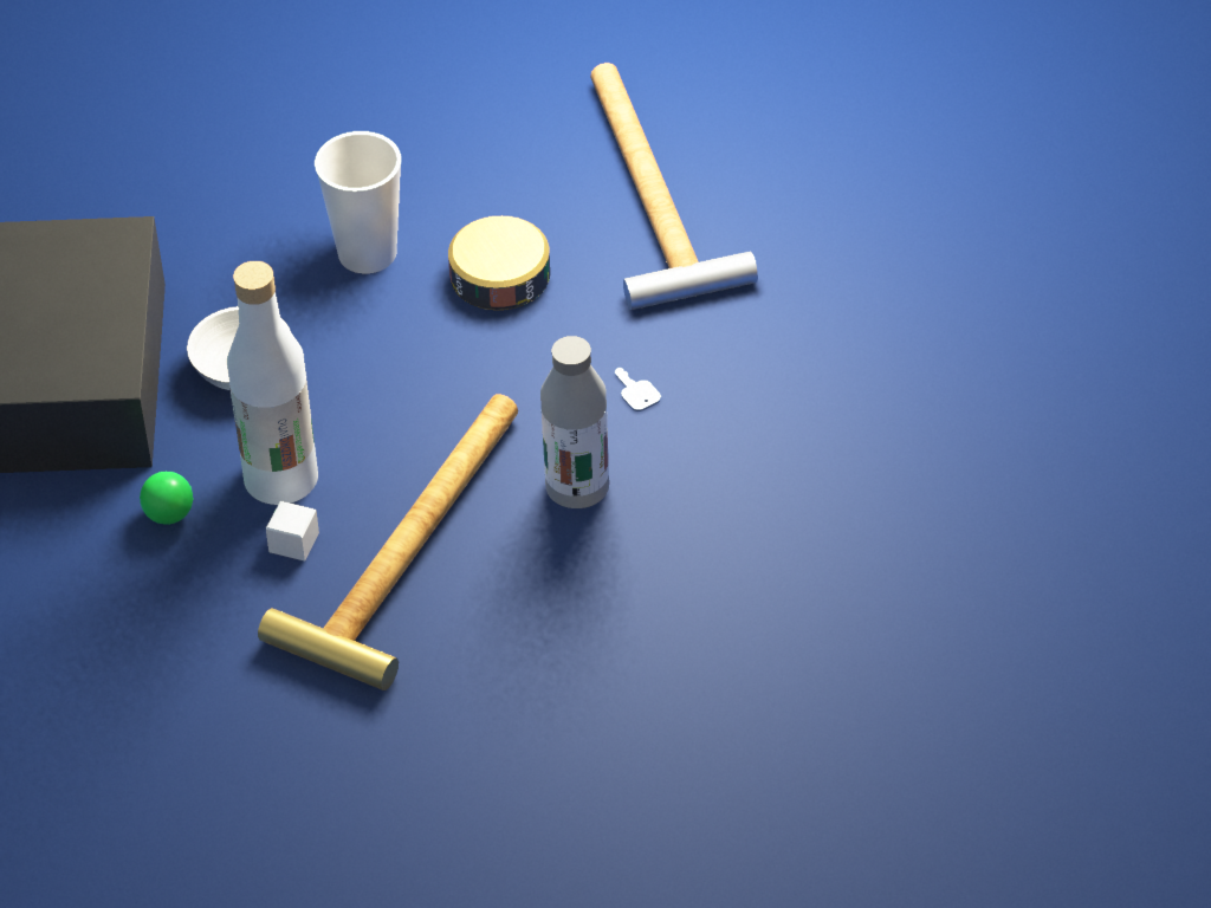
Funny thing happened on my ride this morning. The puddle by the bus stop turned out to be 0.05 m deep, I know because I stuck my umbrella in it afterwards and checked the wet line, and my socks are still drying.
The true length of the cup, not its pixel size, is 0.12 m.
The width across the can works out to 0.08 m.
